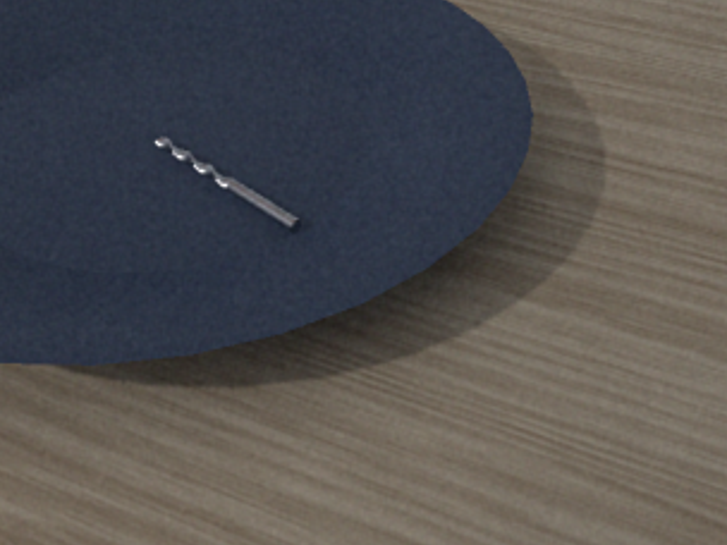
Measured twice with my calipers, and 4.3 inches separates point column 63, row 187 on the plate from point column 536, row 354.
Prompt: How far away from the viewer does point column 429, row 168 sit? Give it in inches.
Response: 7.2

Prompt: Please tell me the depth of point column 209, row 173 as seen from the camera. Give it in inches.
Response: 7.5

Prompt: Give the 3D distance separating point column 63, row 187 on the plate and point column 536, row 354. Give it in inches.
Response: 4.3

